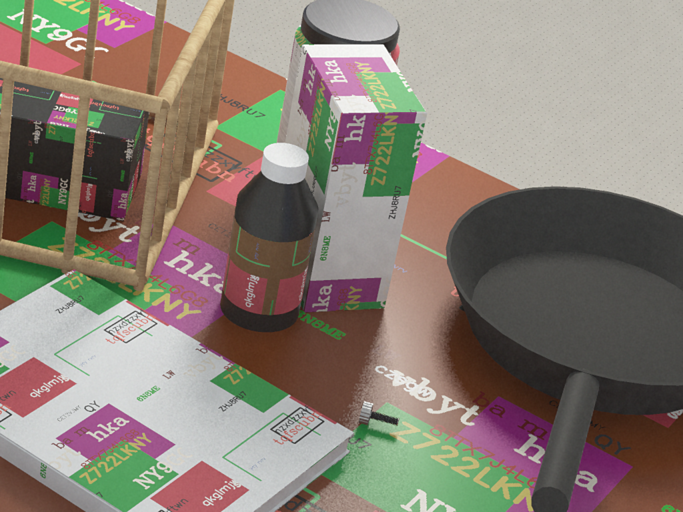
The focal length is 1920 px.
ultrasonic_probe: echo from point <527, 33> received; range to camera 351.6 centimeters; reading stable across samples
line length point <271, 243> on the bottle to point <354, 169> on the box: 8 centimeters.
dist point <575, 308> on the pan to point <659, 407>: 13.1 centimeters.
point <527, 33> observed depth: 351.6 centimeters.
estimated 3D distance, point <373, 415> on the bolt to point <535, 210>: 29.1 centimeters.
